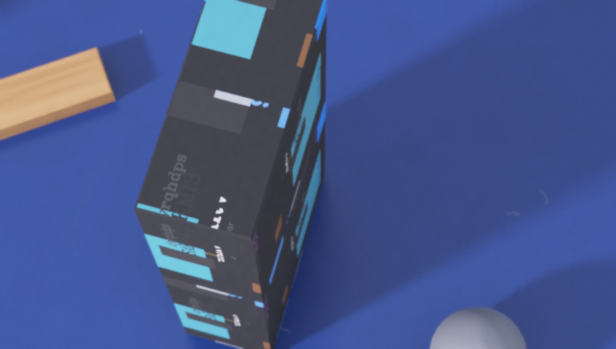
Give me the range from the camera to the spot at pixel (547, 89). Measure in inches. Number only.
24.5
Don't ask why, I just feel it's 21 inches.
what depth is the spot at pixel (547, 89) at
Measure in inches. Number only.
24.5
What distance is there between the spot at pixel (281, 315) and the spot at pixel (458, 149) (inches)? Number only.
4.4
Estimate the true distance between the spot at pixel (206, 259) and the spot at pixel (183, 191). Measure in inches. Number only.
1.6
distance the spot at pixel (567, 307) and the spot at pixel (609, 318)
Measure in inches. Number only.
0.7
